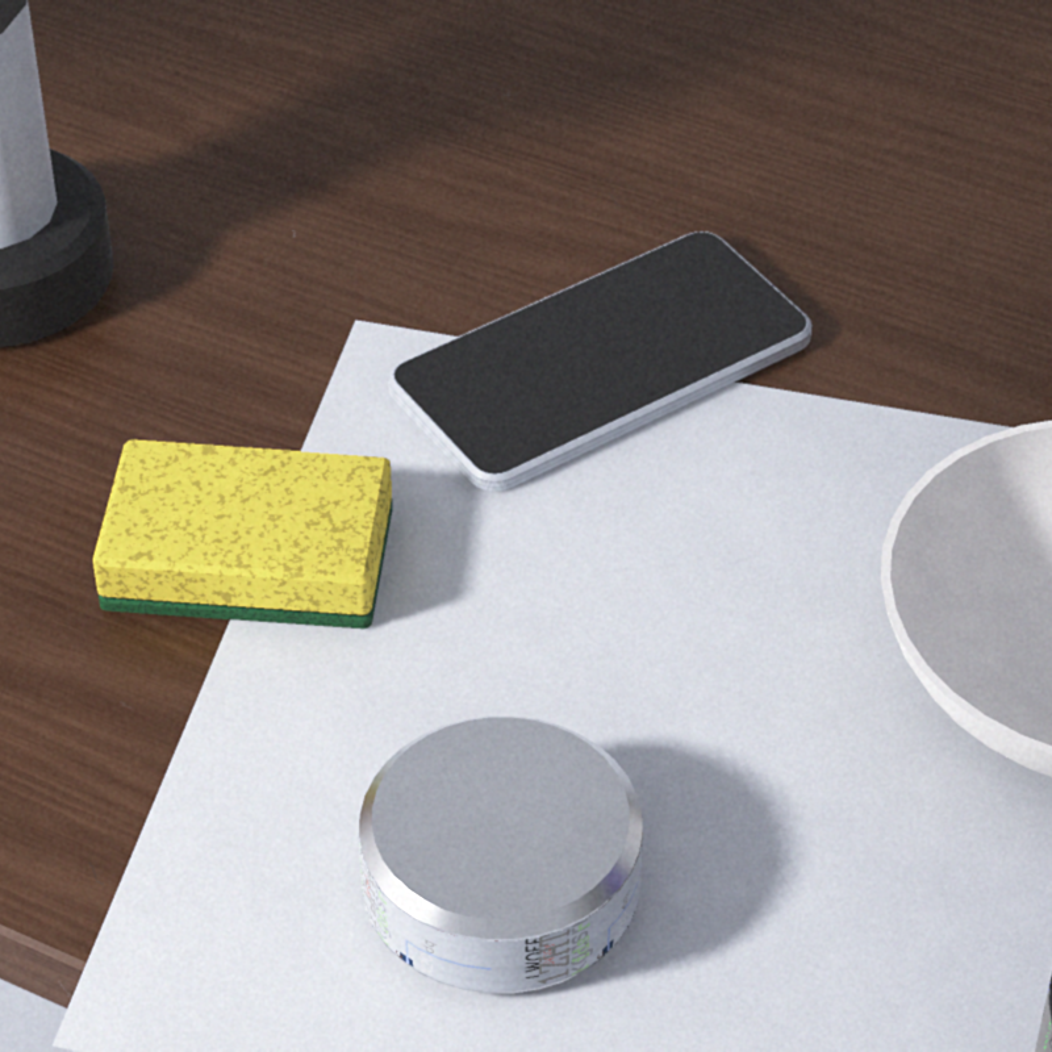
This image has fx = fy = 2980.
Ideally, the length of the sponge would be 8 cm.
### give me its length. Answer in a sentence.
The longest visible dimension of the sponge is 9.4 cm.

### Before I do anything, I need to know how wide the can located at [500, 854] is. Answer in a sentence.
Edge to edge, the can located at [500, 854] spans 8.3 cm.

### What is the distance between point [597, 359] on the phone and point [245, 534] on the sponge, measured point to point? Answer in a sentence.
Going straight from point [597, 359] on the phone to point [245, 534] on the sponge covers 15.8 cm.

